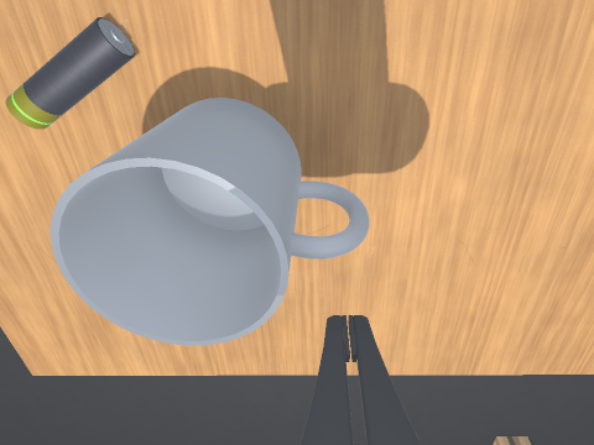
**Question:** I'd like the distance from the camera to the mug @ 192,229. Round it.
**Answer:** 23 centimeters

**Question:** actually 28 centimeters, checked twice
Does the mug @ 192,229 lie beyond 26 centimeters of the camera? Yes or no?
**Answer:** yes

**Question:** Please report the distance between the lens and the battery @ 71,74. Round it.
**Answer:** 22 centimeters

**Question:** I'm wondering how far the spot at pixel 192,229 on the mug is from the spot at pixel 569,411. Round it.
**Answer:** 254 centimeters

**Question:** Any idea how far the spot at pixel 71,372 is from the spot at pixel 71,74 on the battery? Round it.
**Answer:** 34 centimeters

